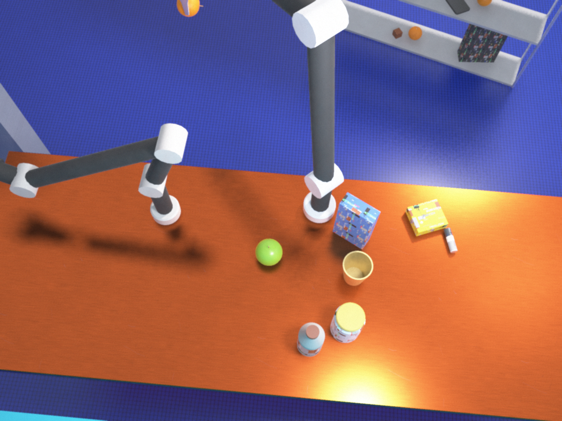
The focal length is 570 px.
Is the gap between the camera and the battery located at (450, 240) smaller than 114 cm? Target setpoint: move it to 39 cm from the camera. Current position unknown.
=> no
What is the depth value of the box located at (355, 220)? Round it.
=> It's roughly 138 cm from the lens.
